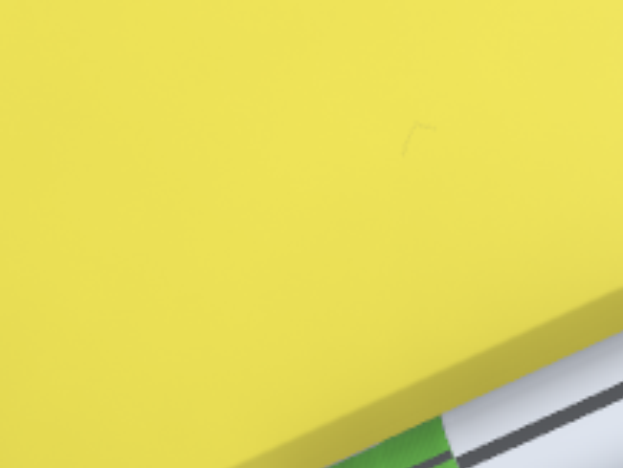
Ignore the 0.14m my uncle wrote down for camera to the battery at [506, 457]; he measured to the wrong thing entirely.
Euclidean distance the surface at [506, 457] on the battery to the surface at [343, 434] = 0.03m
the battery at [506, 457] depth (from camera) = 0.16m
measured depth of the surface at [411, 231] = 0.17m
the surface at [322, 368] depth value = 0.17m
